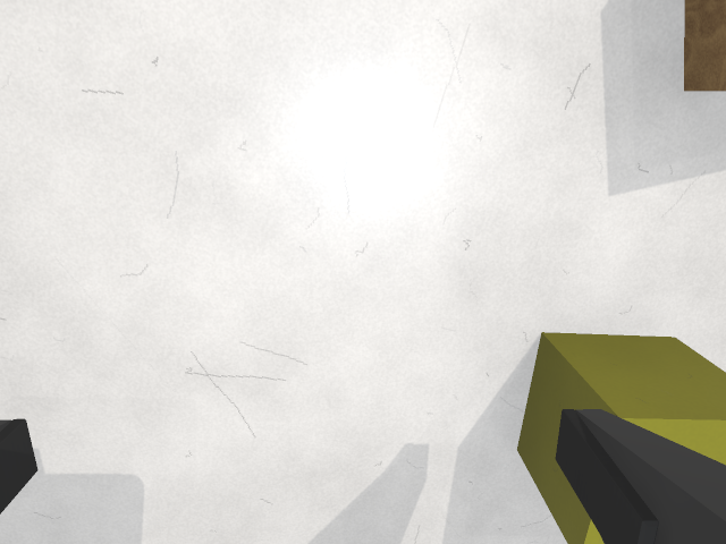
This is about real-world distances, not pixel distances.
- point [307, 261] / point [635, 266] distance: 3 in
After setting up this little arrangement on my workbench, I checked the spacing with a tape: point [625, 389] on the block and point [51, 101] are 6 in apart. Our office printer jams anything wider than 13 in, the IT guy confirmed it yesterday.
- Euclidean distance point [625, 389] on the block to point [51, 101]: 6 in
